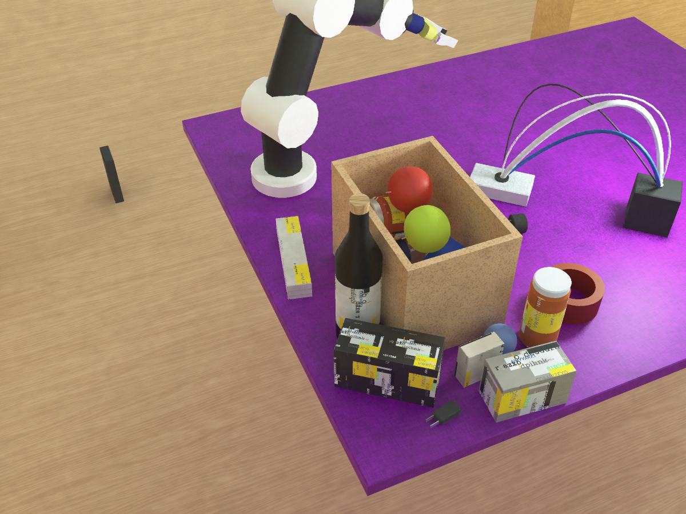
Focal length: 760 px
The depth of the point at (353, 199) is 113.2 centimeters.
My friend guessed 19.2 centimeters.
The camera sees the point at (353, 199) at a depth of 113.2 centimeters.
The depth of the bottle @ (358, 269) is 118 centimeters.
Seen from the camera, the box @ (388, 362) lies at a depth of 117.4 centimeters.
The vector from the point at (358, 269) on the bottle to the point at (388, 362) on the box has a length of 15.1 centimeters.
